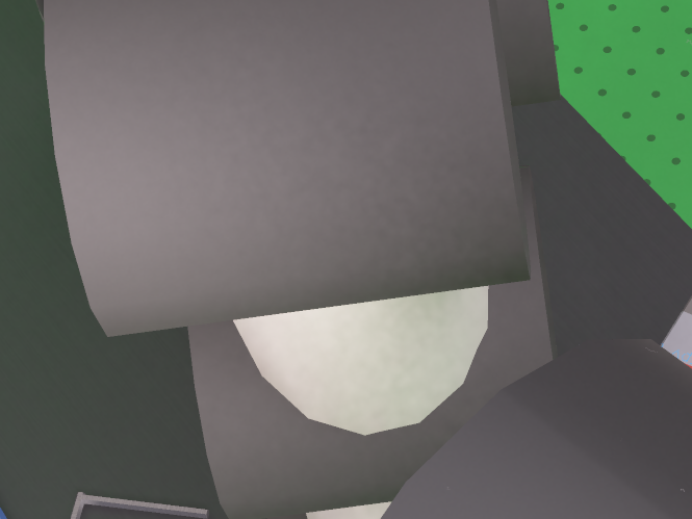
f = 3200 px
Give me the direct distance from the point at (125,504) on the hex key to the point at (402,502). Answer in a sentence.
Taking depth into account, the point at (125,504) on the hex key and the point at (402,502) are 72 centimeters apart.
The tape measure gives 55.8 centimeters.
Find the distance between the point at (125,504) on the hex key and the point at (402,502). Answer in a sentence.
The straight-line distance between the point at (125,504) on the hex key and the point at (402,502) is 55.8 centimeters.
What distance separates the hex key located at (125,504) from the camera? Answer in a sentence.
The depth of the hex key located at (125,504) is 92.6 centimeters.
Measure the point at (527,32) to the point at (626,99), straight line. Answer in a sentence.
The 3D distance between the point at (527,32) and the point at (626,99) comes to 29.9 centimeters.
